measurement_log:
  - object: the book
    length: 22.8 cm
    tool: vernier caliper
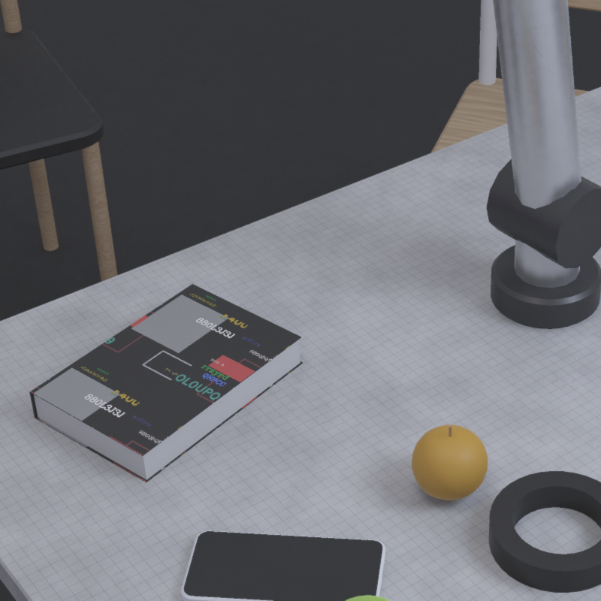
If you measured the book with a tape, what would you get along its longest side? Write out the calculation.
Actual span ~ 22.8 cm (given)
No estimate is needed, so the answer is 22.8 cm.
